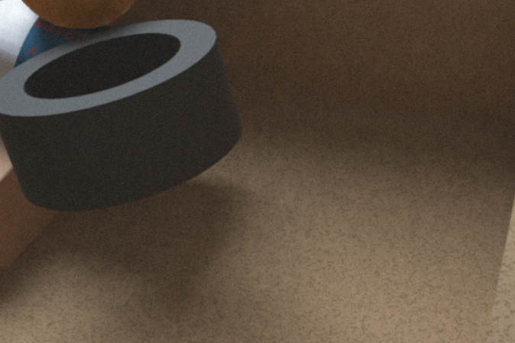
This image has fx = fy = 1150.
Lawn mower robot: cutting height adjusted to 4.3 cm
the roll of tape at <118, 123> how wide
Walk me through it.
Depth ~ 53.1 cm
Edges: (5, 148), (229, 83)
Size in pixels = sqrt((229 - 5)**2 + (148 - 83)**2) = 233 px
Real size = depth * size in pixels / focal length = 53.1 * 233 / 1150 = 10.8 cm
